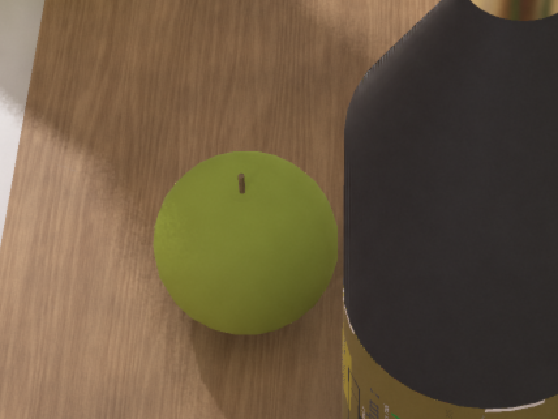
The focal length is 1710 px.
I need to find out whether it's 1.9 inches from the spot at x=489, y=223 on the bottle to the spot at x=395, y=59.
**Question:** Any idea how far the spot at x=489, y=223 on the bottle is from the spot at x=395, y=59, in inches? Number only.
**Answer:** 2.1

